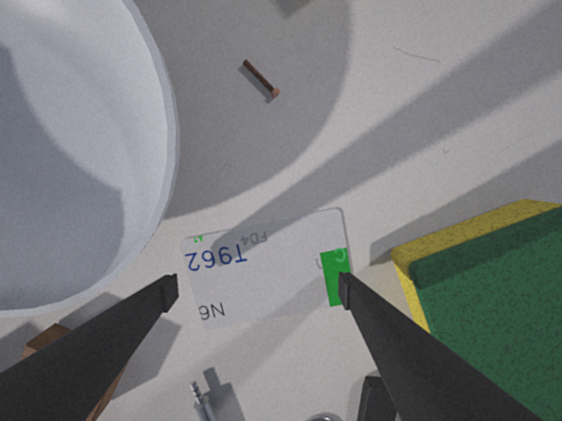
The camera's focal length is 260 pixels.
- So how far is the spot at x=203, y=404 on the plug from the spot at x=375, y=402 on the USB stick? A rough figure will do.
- Around 10 centimeters.
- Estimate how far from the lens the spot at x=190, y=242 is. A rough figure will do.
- Around 14 centimeters.
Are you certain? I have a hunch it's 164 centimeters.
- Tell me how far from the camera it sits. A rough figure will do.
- Around 14 centimeters.
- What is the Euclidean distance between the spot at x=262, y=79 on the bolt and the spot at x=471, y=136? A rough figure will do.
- Around 11 centimeters.
